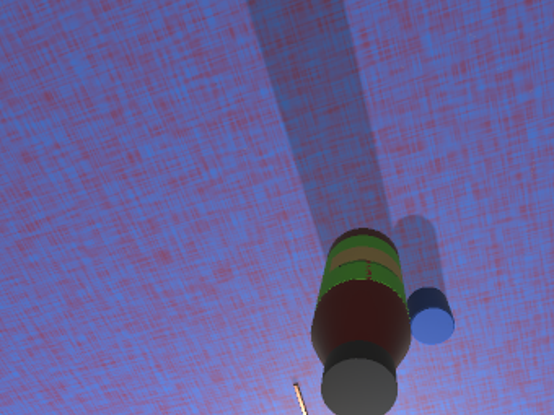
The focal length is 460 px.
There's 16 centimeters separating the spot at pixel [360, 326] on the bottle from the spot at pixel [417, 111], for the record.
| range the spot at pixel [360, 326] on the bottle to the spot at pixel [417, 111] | 16 centimeters |
